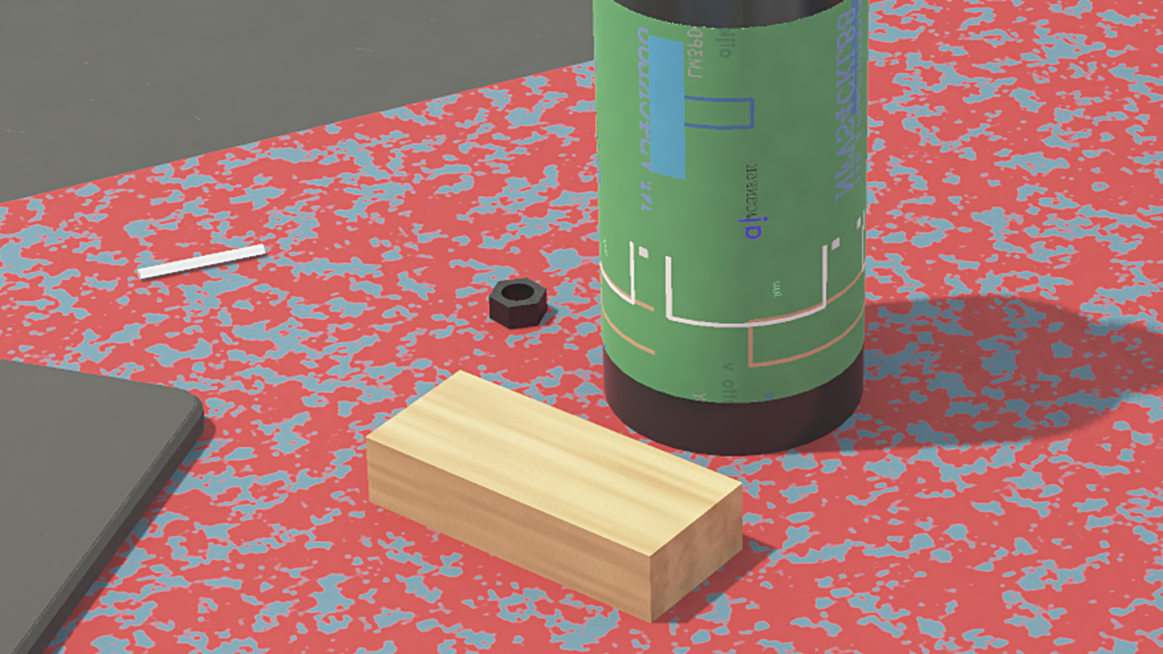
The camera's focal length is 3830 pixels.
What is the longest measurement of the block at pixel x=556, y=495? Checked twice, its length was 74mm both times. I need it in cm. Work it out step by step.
Real size ~ 7.4 cm, as given
There's nothing to calculate: the length is 7.4 cm.
